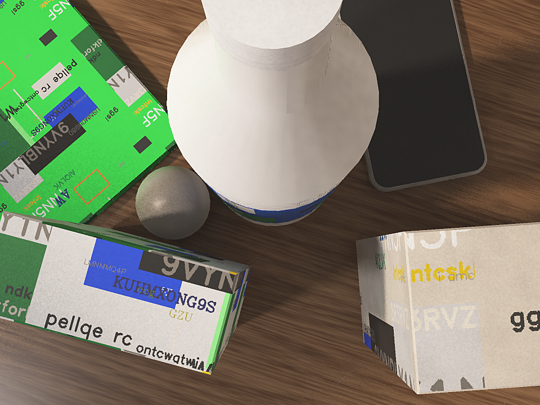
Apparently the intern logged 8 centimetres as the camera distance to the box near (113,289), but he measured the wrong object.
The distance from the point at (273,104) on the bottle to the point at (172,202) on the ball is 21 centimetres.
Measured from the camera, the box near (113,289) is 27 centimetres away.
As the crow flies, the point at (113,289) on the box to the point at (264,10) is 15 centimetres.
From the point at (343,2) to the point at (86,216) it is 20 centimetres.
